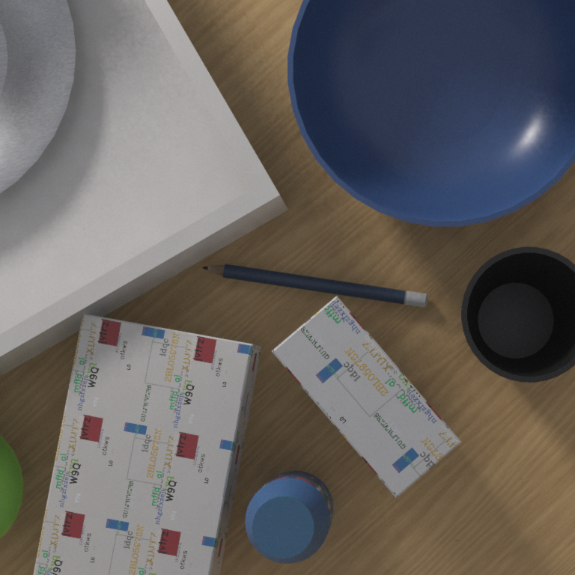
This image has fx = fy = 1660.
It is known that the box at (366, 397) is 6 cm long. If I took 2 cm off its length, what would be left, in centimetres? That comes to 4 cm.
